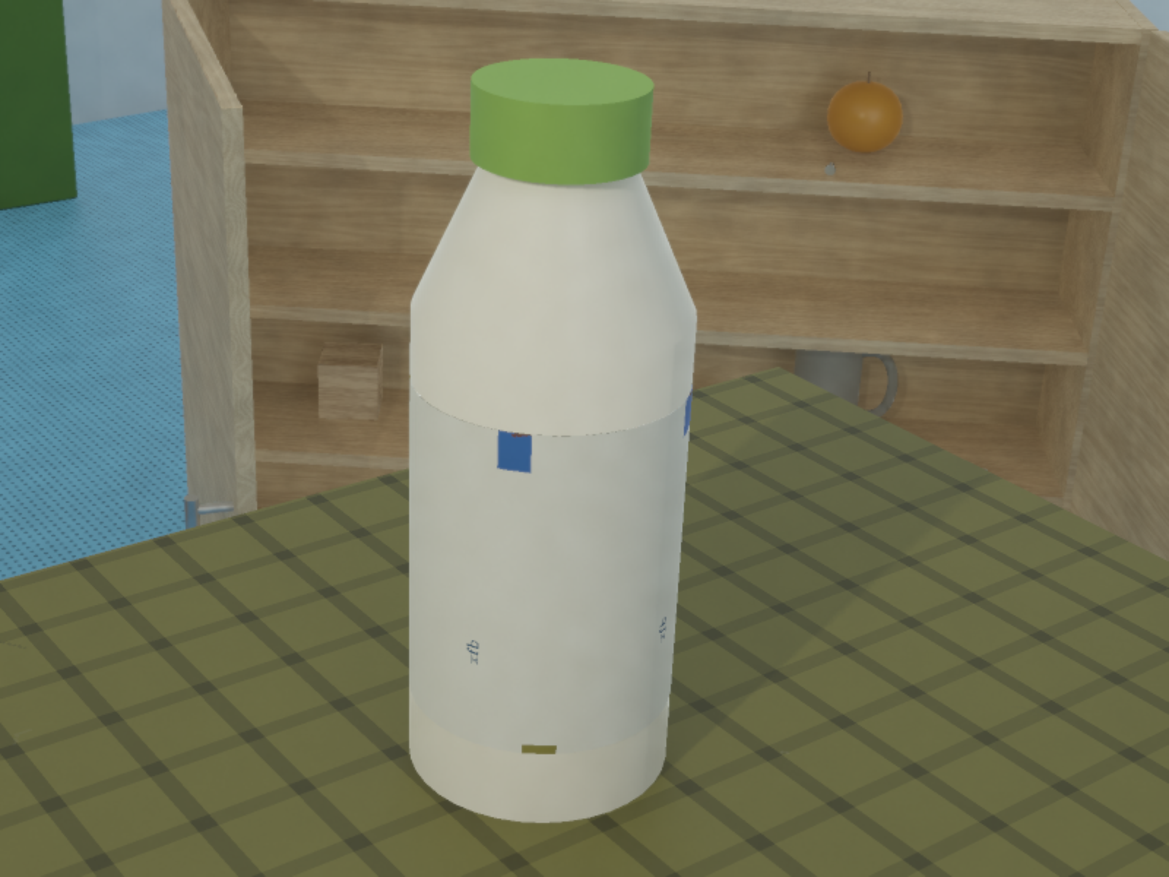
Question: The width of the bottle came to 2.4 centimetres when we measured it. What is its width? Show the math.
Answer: True size = 2.4 cm (as stated)
No estimate is needed, so the answer is 2.4 cm.
